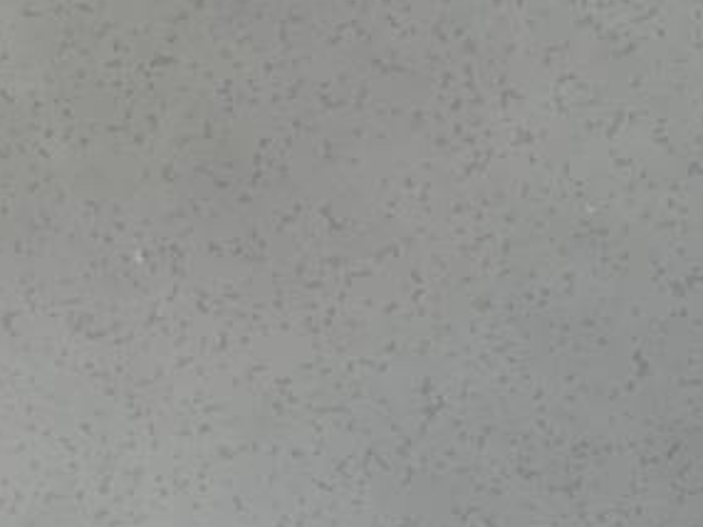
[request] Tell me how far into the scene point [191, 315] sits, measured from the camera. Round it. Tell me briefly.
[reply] Depth: 25cm.
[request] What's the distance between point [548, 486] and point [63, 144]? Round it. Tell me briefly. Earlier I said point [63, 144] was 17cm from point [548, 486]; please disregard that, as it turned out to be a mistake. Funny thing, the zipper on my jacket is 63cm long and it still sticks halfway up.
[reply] About 18cm, straight-line.
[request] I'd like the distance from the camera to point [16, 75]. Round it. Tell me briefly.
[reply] Maybe 24cm.
